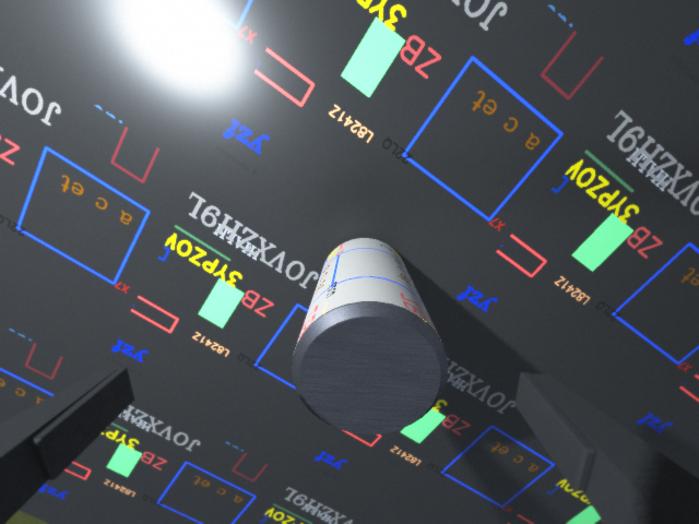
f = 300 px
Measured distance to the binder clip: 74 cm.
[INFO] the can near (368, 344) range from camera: 12 cm
